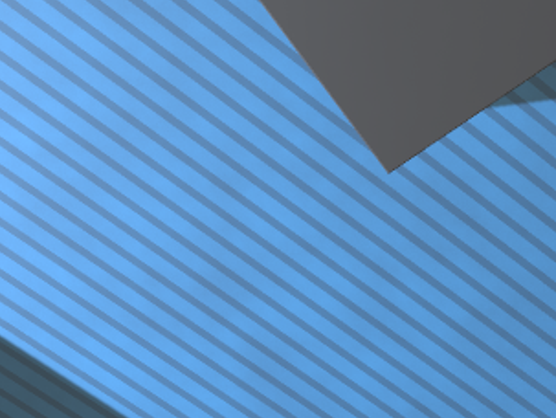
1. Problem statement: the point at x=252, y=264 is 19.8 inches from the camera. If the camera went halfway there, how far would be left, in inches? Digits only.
9.9
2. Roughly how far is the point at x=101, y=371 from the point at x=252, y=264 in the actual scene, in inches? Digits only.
4.7
